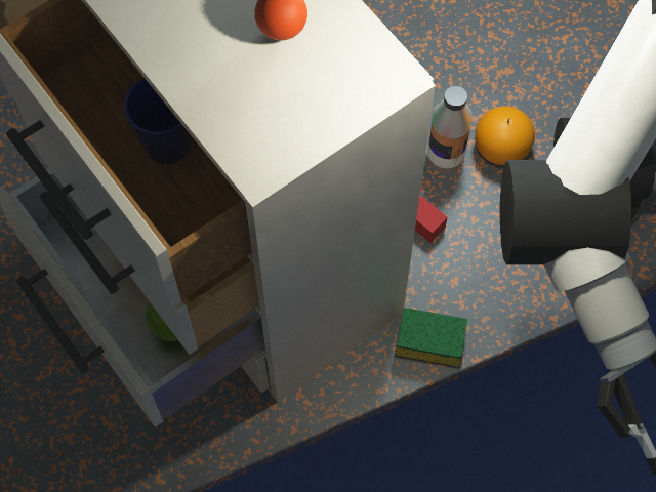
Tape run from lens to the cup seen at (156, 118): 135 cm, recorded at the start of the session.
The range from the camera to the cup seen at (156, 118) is 135 cm.
